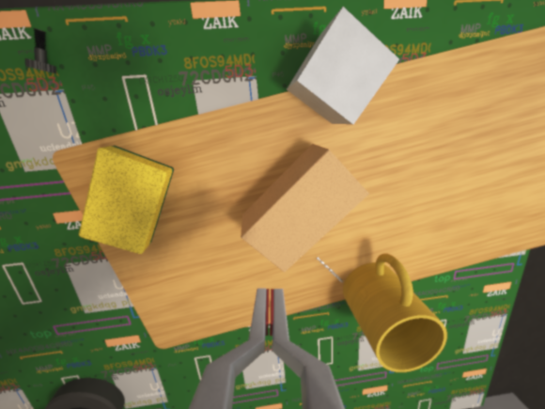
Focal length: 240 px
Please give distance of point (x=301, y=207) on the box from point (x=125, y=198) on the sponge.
6.5 inches.
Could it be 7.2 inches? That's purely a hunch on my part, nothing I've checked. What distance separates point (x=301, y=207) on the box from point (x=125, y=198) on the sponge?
6.5 inches.
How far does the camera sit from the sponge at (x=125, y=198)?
9.2 inches.
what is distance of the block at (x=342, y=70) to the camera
7.3 inches.
